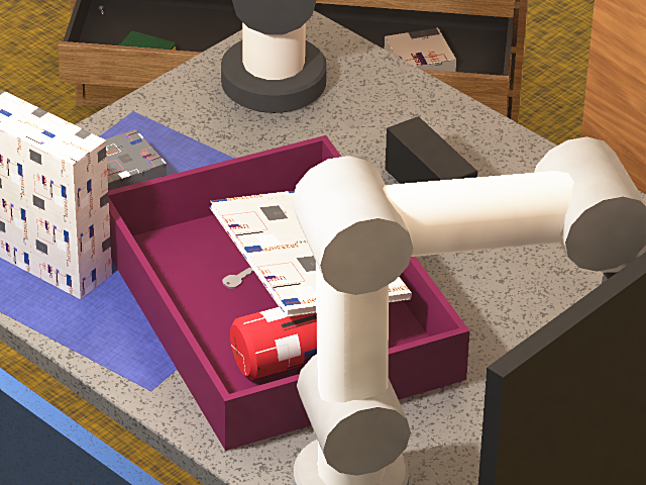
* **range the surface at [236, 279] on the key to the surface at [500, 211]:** 0.6 metres
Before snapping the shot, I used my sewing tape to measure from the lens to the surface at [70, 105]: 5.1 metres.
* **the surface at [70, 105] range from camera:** 5.1 metres
